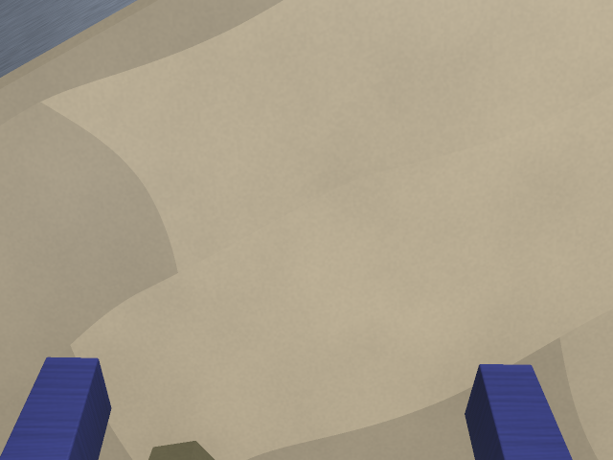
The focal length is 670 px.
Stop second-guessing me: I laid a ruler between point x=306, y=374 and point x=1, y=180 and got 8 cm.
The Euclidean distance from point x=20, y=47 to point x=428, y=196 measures 111 cm.
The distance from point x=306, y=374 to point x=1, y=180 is 8 cm.
